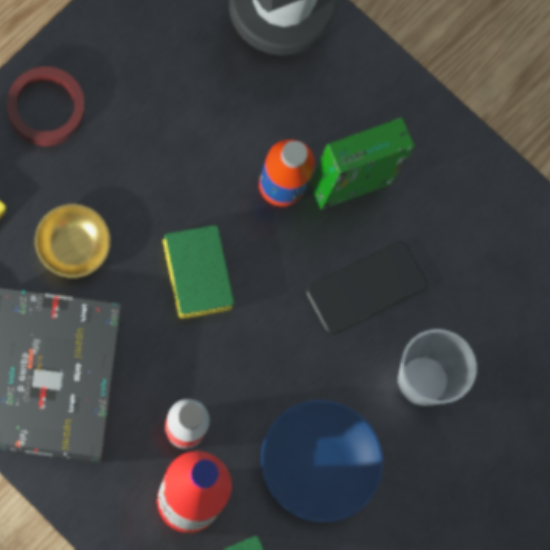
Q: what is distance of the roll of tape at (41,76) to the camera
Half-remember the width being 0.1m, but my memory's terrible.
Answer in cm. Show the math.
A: Physical size ~ 9.6 cm
Edge pixels: (8, 106), (83, 106)
Apparent size = 83 - 8 = 75 px
Focal length ~ 1960 px
Depth = focal length * physical size / apparent size = 1960 * 9.6 / 75 = 250.9 cm
